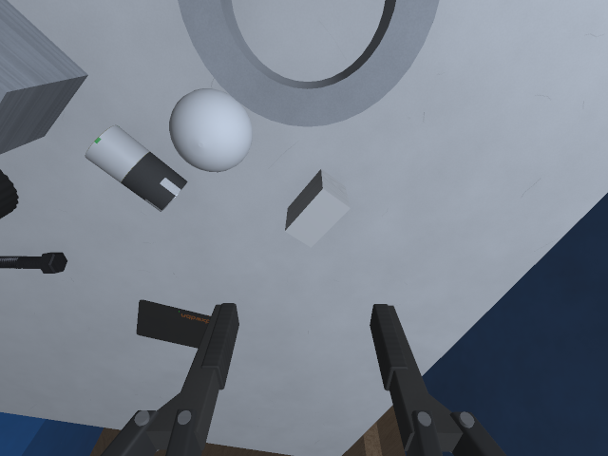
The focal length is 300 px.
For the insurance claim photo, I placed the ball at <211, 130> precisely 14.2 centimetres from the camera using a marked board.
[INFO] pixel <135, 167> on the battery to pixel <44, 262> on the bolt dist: 13 centimetres.
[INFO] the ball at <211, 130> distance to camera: 14.2 centimetres.
